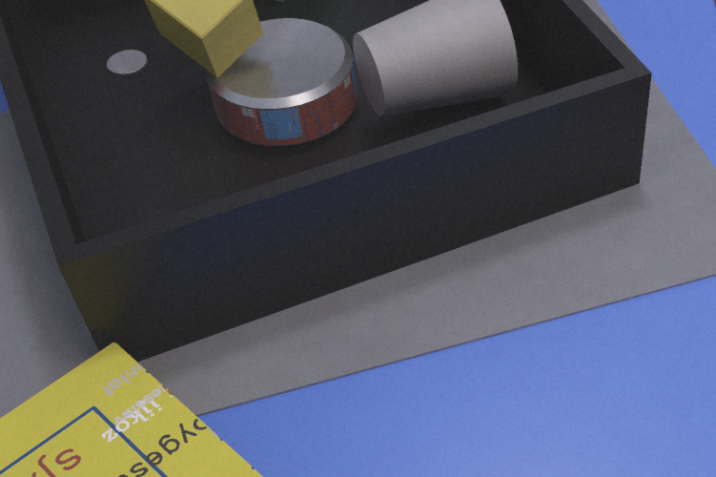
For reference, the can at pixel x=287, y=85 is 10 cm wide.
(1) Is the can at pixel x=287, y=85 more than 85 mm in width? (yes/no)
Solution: yes
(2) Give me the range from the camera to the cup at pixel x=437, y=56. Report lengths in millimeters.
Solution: 732
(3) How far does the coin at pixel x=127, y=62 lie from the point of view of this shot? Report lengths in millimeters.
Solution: 833
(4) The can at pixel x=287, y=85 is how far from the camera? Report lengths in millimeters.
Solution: 746
